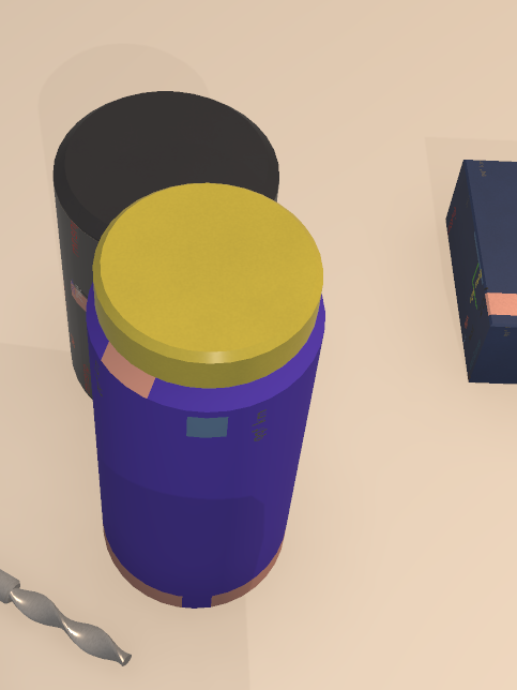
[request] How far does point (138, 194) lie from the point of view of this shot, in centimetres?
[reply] approximately 35.9 centimetres
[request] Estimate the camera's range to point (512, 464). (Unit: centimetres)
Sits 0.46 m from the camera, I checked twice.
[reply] 46 centimetres
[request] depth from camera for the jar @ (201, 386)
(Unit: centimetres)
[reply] approximately 29.8 centimetres
